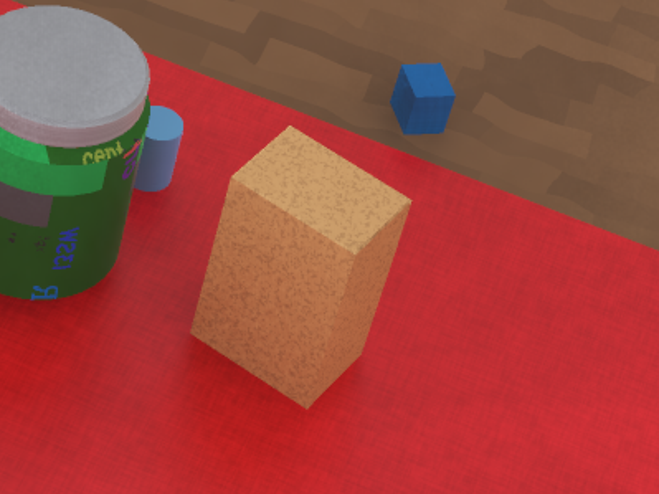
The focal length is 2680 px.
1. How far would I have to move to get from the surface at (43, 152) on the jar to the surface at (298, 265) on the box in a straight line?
4.4 in
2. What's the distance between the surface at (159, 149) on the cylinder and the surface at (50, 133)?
4.8 in
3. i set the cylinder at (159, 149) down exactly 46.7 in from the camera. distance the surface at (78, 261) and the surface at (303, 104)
7.3 in
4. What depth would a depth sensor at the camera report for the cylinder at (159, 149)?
46.7 in
